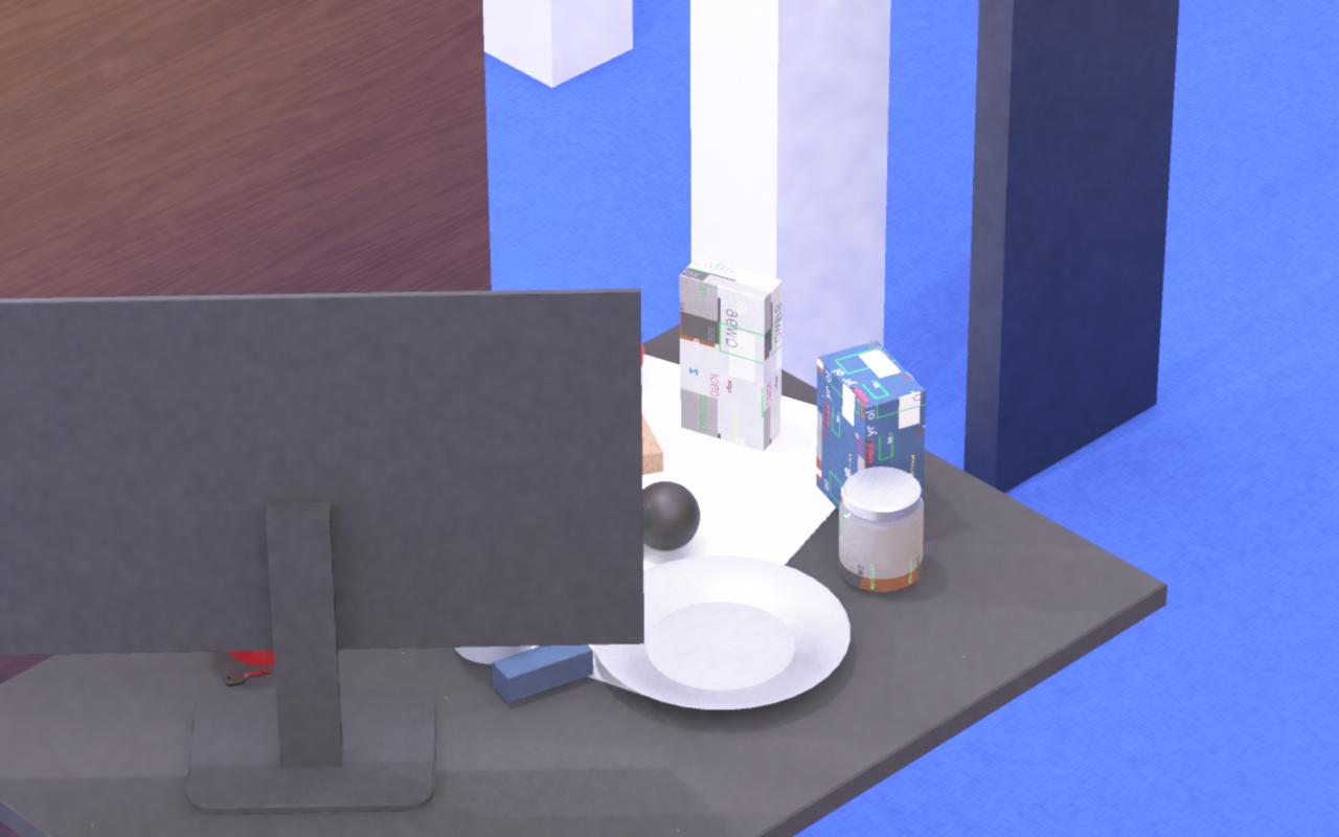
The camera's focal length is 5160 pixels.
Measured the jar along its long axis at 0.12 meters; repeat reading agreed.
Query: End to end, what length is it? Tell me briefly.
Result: The true length of the jar, not its pixel size, is 0.12 meters.
